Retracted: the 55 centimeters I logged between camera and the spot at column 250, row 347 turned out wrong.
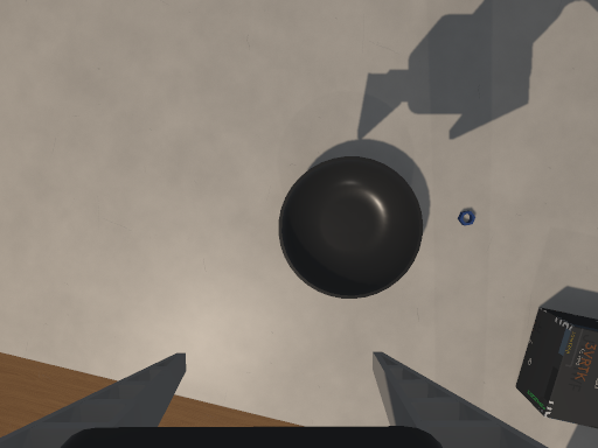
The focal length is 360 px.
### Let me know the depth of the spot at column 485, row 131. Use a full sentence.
Relative to the camera, the spot at column 485, row 131 sits at a depth of 34.1 centimeters.

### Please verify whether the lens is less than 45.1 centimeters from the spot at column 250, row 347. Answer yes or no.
Yes

